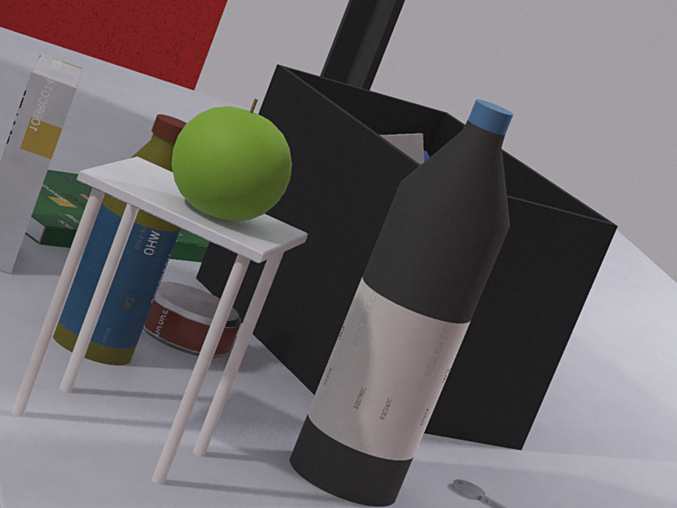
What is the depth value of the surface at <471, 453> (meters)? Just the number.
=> 1.78
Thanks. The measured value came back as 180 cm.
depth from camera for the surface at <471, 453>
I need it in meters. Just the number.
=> 1.8
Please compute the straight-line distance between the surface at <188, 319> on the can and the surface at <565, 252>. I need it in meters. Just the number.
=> 0.33
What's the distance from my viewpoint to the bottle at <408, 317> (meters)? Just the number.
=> 1.54
